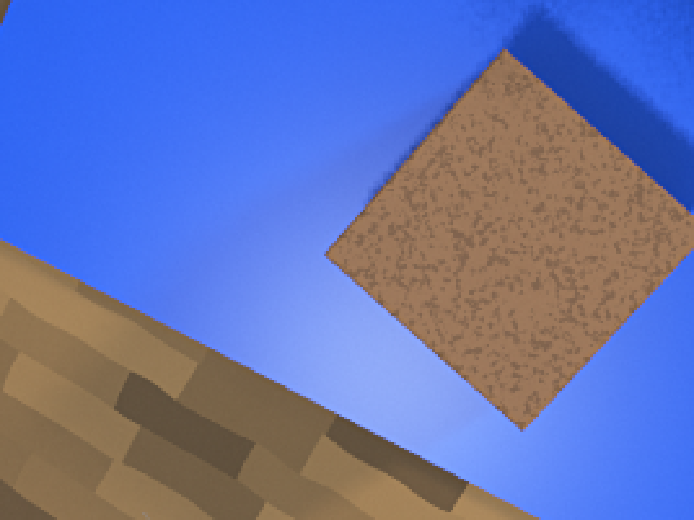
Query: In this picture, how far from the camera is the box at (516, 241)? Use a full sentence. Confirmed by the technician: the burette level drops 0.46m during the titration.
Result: The depth of the box at (516, 241) is 0.345m.
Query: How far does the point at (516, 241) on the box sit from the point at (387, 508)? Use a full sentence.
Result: A straight line from the point at (516, 241) on the box to the point at (387, 508) would be 0.118m long.
